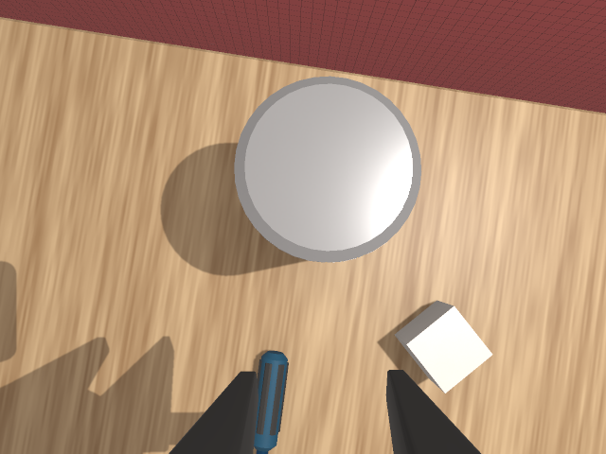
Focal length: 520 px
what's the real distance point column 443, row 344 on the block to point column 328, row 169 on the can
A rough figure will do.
5 inches.

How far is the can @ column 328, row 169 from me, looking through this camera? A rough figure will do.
7 inches.

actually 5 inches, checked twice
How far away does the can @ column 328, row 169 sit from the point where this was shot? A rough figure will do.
5 inches.

